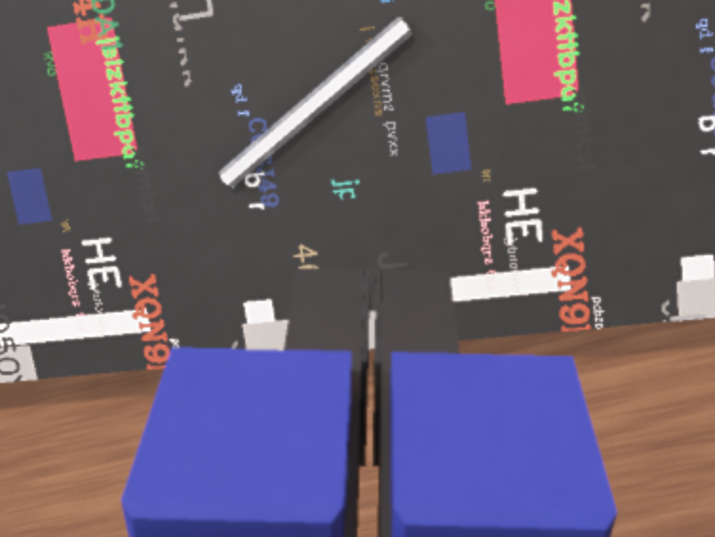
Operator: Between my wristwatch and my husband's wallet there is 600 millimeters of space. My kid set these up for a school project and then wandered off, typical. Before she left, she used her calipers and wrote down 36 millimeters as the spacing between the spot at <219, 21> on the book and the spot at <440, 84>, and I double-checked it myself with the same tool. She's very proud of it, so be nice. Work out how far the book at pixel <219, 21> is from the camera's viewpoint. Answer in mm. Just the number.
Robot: 132
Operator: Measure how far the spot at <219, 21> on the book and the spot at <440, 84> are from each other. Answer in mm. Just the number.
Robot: 36
